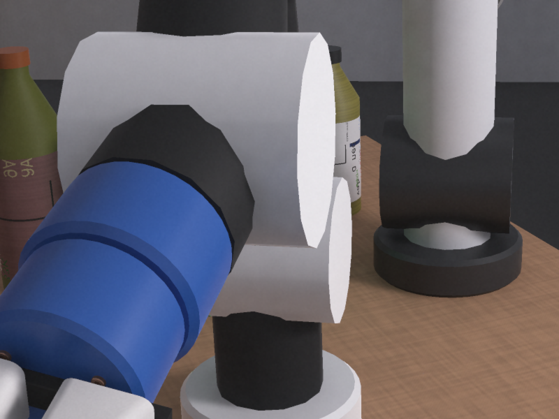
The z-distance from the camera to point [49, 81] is 4.642 meters.
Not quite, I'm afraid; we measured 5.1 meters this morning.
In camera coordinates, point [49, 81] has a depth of 5.1 meters.
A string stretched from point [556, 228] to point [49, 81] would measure 2.833 meters.
